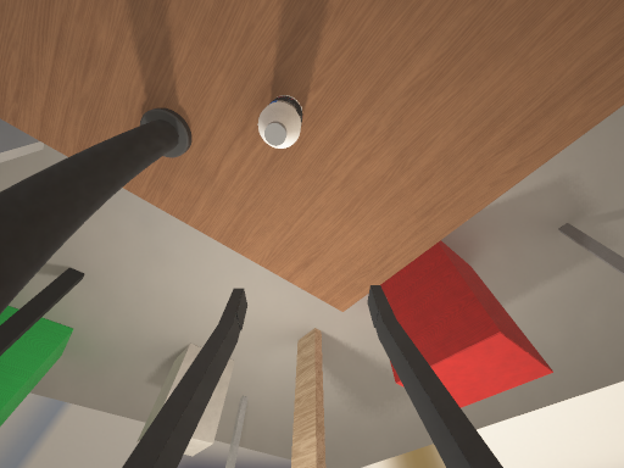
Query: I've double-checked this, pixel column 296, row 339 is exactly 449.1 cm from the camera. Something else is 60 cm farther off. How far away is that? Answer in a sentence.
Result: That would be 509.1 cm.
